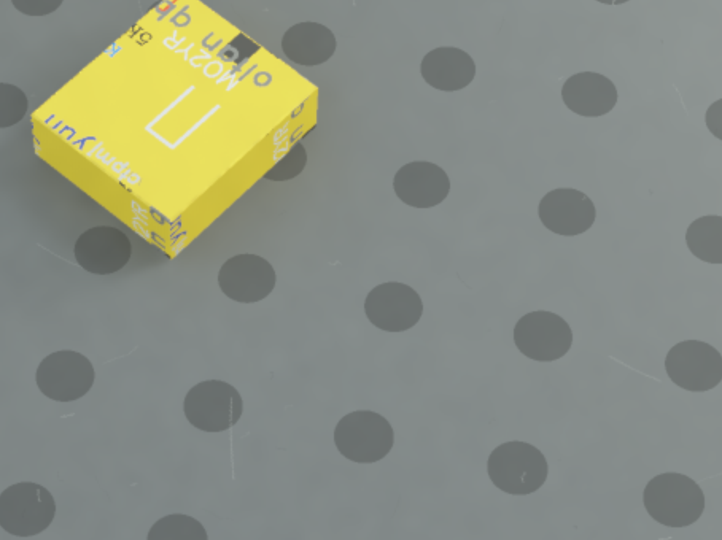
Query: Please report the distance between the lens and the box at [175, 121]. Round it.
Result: ~92 centimetres
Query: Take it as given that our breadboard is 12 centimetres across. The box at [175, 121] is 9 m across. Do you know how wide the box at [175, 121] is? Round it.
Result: That 9 m doesn't fit this picture. I'd estimate 9 centimetres.
